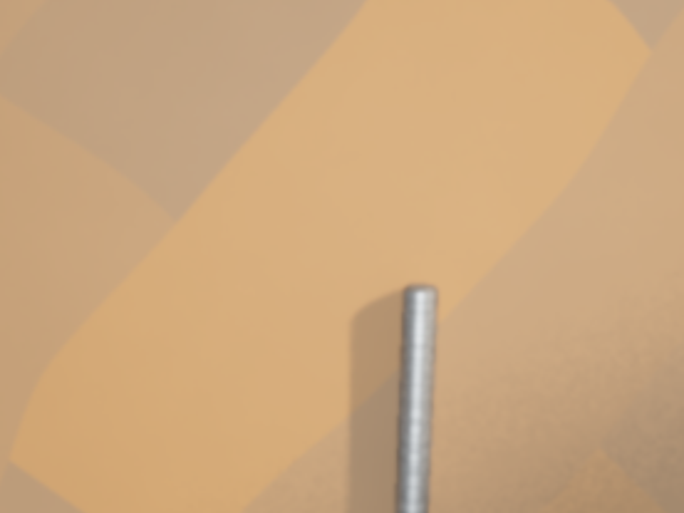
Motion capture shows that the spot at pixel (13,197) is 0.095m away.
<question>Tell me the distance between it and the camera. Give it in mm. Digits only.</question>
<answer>95</answer>
